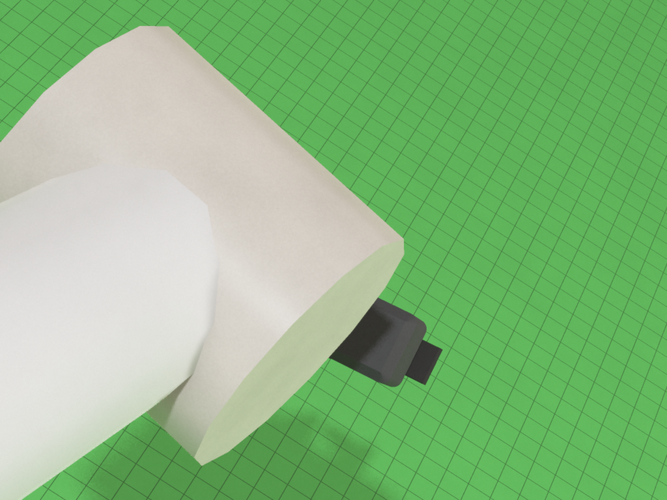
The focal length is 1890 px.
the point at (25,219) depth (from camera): 51.5 cm.
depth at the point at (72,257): 50.6 cm.
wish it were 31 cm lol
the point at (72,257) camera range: 50.6 cm.
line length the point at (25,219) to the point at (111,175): 4.4 cm.
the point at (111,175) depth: 55.2 cm.
